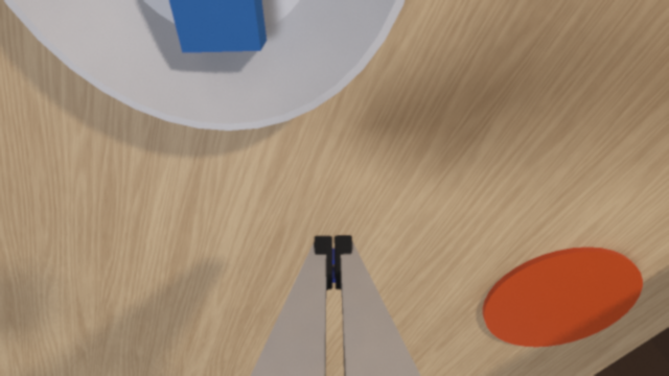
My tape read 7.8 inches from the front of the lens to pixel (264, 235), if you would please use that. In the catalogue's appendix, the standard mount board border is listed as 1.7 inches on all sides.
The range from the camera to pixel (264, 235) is 7.8 inches.
